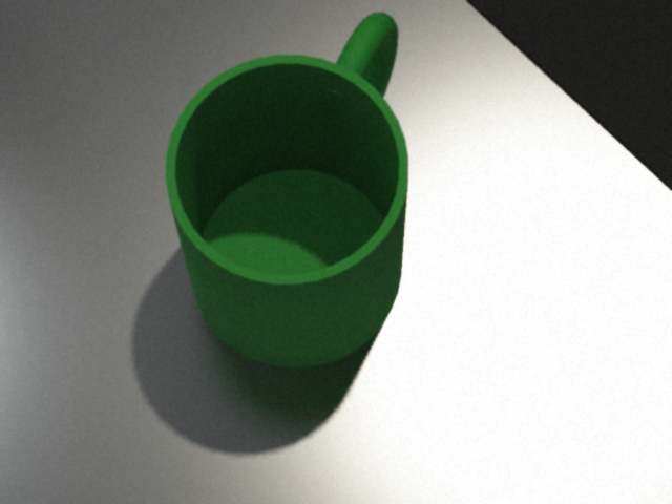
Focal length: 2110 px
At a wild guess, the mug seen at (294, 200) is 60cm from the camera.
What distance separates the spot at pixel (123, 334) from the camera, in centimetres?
72.7

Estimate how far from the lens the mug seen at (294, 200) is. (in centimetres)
73.7

